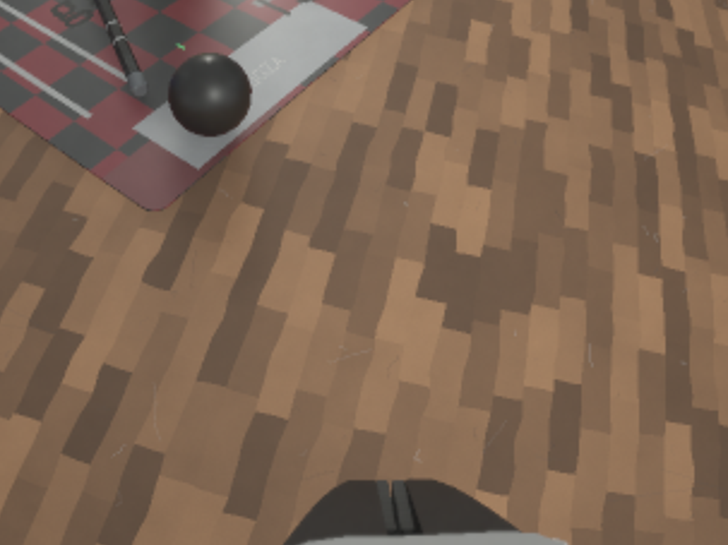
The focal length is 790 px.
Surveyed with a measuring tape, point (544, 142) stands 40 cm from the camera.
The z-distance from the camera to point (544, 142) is 40 cm.
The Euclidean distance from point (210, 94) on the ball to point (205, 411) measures 14.3 cm.
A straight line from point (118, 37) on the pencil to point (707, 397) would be 34.4 cm long.
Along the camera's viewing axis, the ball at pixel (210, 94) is 34.5 cm out.
